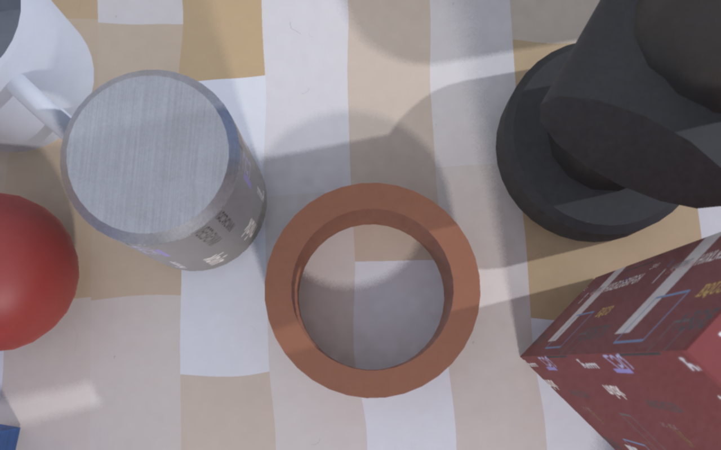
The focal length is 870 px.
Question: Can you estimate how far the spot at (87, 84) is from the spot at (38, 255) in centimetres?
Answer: about 11 centimeters

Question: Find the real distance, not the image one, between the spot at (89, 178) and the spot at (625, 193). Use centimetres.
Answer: about 25.1 centimeters

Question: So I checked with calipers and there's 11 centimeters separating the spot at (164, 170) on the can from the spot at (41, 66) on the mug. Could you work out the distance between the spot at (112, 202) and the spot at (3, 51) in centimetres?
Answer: about 19 centimeters

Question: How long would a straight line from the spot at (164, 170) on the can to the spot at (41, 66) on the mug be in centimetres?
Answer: 11 centimeters

